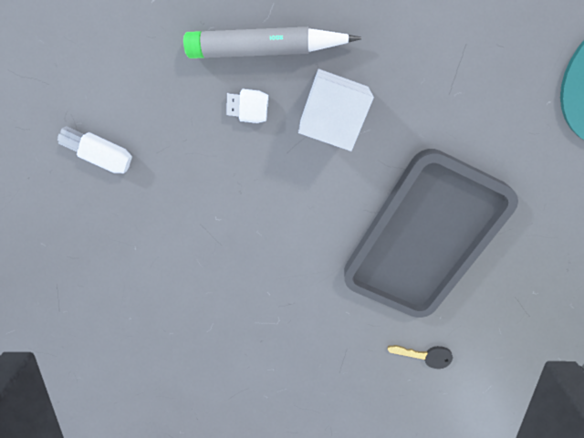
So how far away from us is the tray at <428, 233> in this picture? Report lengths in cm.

31.9 cm

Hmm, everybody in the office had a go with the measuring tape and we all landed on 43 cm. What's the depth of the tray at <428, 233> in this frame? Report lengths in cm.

43 cm

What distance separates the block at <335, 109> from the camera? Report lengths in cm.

33.9 cm

